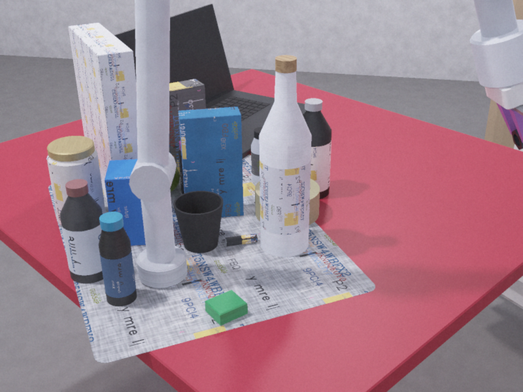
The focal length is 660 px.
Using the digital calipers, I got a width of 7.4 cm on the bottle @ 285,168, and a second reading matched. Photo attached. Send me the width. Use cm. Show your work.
Actual span = 7.4 cm (as stated)
Answer: 7.4 cm
